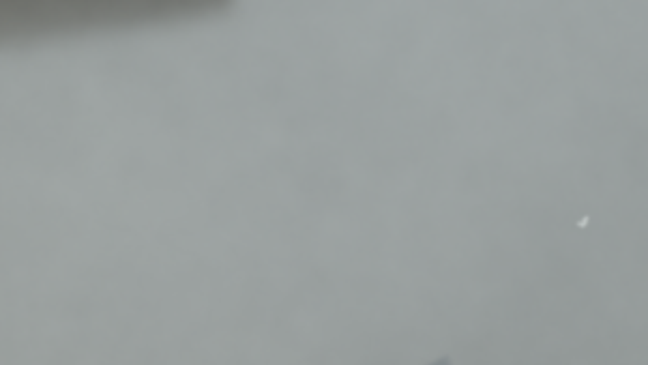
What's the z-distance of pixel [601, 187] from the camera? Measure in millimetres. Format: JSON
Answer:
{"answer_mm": 225}
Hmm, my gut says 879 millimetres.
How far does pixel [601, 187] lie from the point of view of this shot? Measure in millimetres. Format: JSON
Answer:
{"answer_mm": 225}
